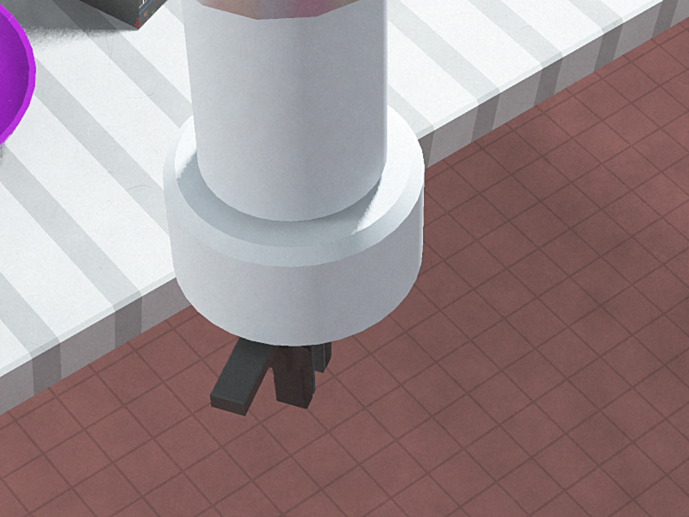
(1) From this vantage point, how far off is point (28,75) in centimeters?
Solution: around 83.2 centimetres
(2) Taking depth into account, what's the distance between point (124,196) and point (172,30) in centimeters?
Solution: around 10.4 centimetres
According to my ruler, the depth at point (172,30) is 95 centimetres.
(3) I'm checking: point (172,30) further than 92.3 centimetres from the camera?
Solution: yes
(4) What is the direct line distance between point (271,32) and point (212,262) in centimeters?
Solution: around 8.2 centimetres
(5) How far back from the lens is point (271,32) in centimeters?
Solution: around 46.6 centimetres
